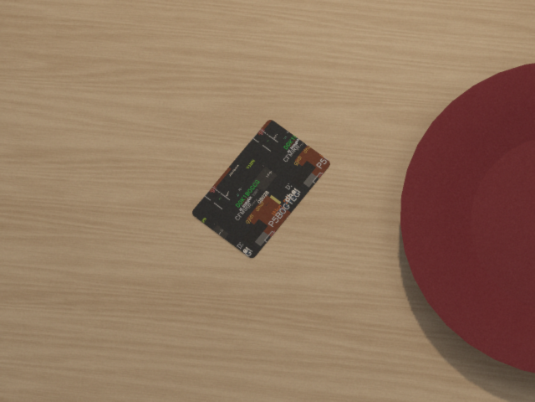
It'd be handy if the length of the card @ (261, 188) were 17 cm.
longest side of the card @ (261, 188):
9 cm.
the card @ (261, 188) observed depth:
124 cm.
